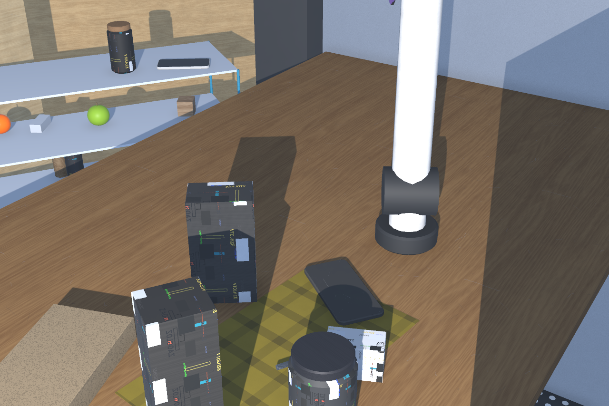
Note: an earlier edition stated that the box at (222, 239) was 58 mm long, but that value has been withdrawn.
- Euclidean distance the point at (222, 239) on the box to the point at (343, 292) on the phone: 213 mm
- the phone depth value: 1193 mm
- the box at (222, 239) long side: 191 mm
